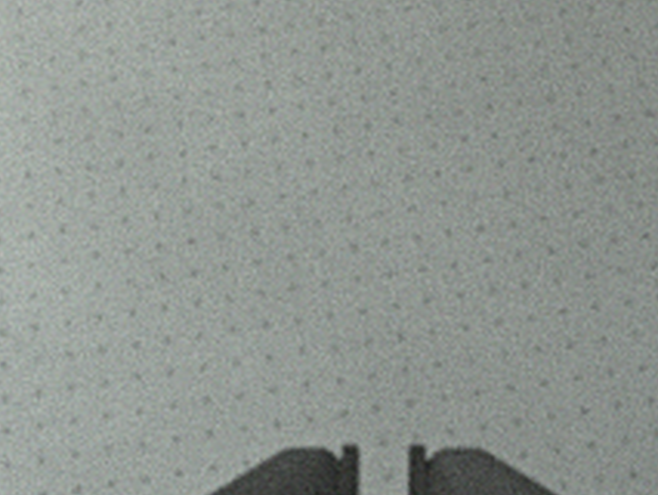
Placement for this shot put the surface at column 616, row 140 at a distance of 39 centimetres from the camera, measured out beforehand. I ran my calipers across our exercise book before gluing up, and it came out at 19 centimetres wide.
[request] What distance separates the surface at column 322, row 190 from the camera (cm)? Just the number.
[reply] 39.2
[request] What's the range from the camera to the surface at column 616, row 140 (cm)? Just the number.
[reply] 39
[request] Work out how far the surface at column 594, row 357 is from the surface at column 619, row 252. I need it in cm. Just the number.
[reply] 3.8
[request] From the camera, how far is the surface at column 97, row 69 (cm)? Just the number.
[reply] 41.2
